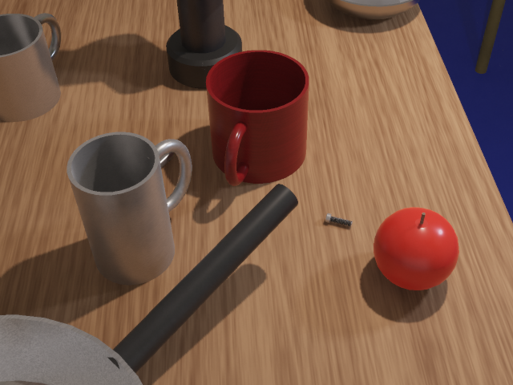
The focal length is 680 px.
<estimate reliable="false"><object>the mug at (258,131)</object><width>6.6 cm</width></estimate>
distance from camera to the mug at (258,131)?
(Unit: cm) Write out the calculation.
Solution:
Actual span ≈ 8.4 cm
Edge pixels: (209, 120), (307, 112)
Apparent span = √((307 − 209)² + (120 − 112)²) = 98 px
Depth = focal length × actual span / apparent span = 680 × 8.4 / 98 = 58.3 cm
